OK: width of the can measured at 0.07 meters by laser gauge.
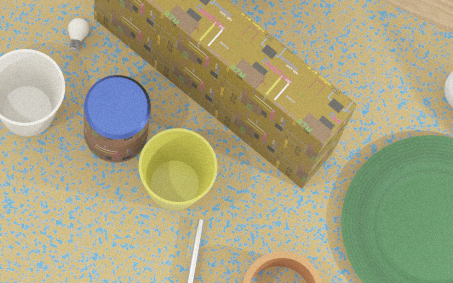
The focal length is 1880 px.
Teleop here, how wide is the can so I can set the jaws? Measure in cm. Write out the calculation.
Actual size ≈ 7.0 cm (given)
Answer: 7.0 cm
